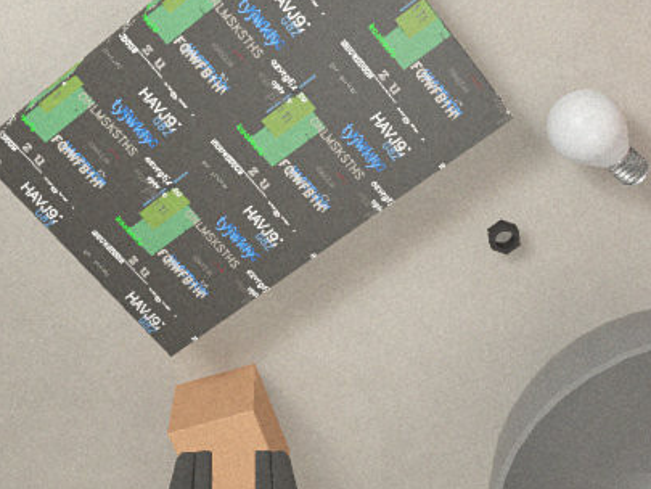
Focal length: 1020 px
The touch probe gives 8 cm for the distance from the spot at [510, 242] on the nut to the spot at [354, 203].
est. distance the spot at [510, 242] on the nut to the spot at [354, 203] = 8 cm
